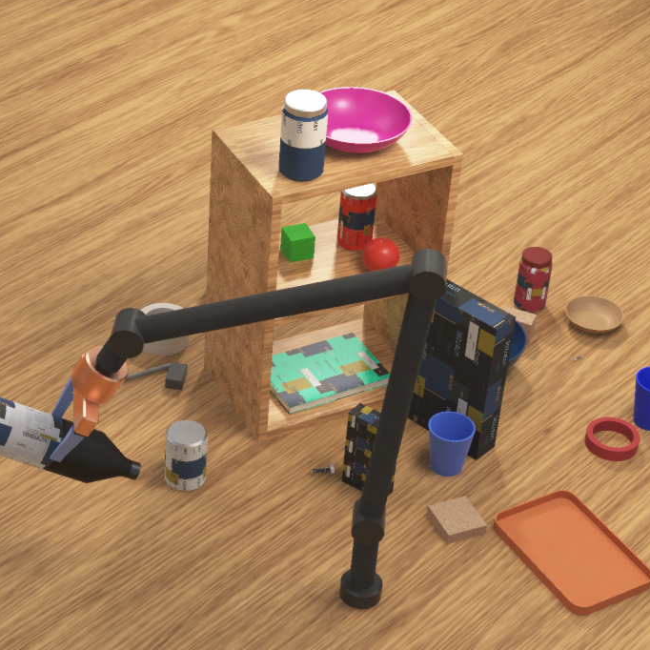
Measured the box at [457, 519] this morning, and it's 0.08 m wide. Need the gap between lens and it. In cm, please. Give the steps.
Real size: about 8.0 cm (your figure)
Opposite edges: (434, 525), (478, 514)
Apparent size = sqrt((478 - 434)^2 + (525 - 514)^2) = 45 px
Focal length: about 1770 px
Depth = focal length * real size / apparent size = 1770 * 8.0 / 45 = 314.7 cm
